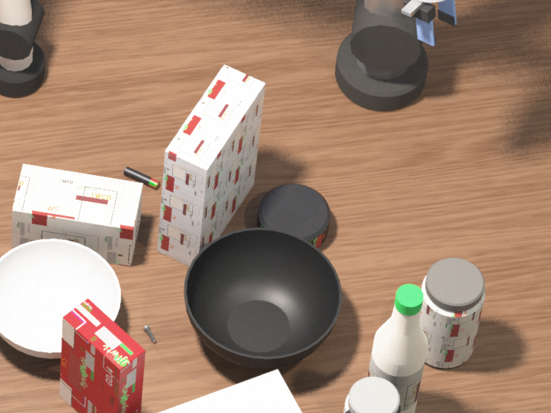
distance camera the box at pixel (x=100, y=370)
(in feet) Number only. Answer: 12.2
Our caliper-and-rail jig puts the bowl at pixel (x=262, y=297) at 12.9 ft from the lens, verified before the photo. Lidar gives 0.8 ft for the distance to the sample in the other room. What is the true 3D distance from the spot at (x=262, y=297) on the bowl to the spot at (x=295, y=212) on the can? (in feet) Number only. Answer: 0.4
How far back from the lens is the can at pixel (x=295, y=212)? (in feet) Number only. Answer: 13
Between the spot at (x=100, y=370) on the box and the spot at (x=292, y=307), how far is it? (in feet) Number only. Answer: 1
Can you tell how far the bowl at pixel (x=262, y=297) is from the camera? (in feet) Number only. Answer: 12.9
